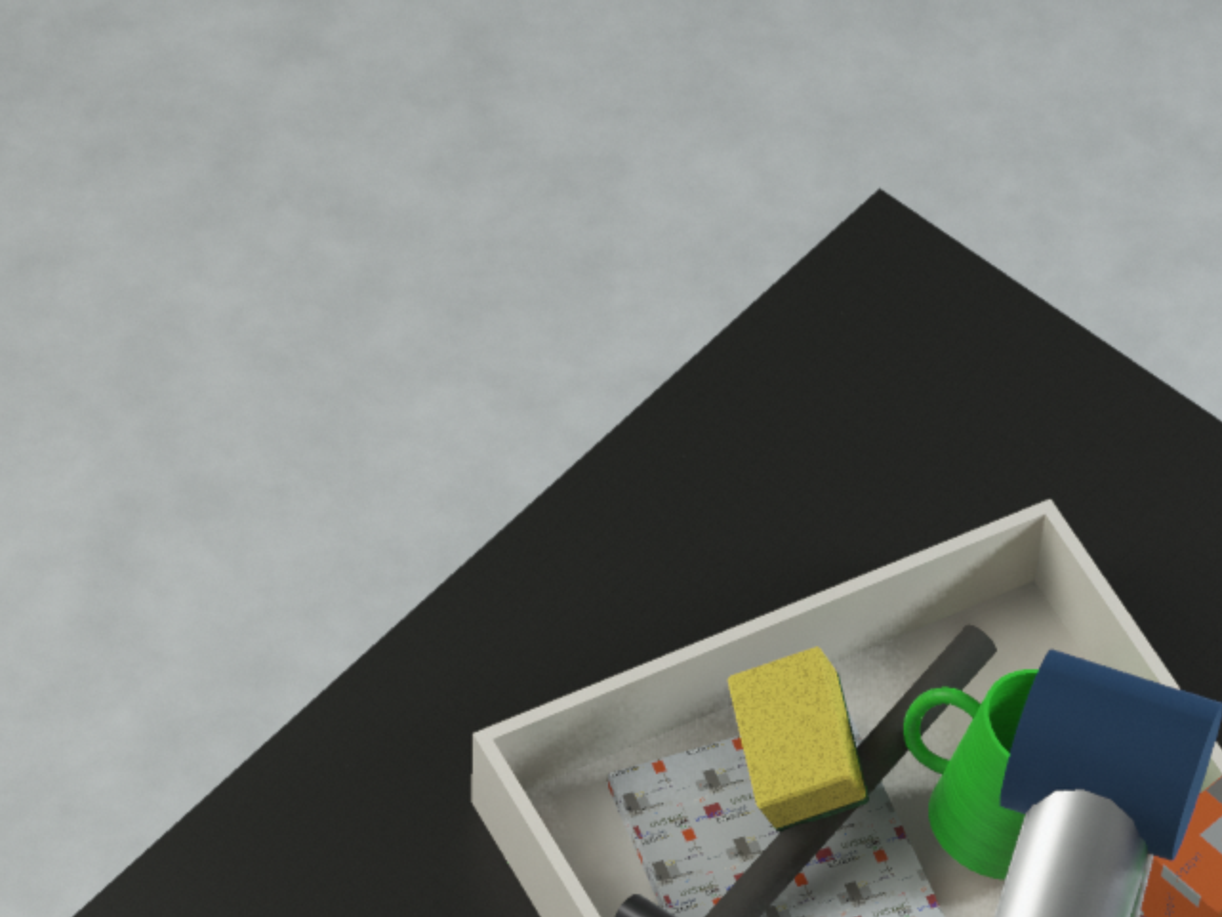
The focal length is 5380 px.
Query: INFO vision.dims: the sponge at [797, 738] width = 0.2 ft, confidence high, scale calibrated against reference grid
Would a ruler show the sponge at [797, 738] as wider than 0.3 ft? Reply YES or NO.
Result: NO
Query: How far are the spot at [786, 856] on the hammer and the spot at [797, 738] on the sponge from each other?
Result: It comes to 0.2 ft.
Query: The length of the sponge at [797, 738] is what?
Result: It's 0.3 ft long.
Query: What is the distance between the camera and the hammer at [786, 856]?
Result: It's 9.6 ft away.
